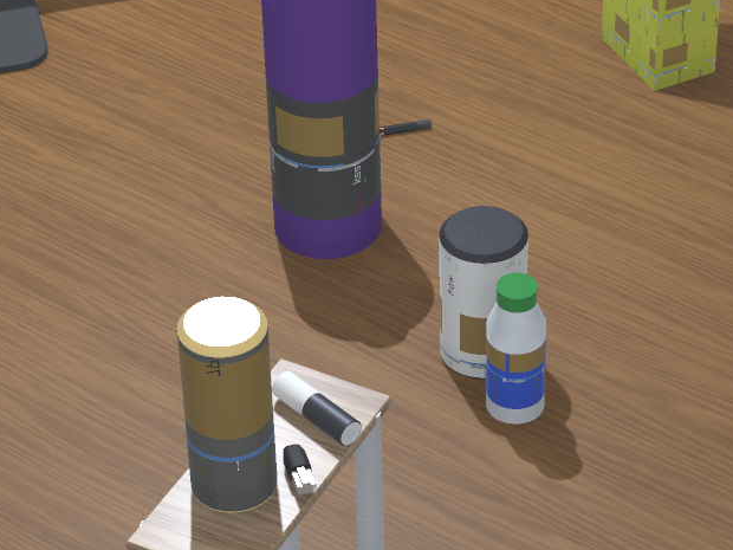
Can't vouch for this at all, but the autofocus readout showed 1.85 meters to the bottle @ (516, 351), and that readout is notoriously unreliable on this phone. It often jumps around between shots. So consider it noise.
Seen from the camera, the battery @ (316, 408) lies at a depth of 1.69 meters.
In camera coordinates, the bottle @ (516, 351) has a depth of 1.97 meters.
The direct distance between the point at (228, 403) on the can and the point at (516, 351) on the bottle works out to 0.43 meters.
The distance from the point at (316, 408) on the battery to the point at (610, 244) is 0.55 meters.
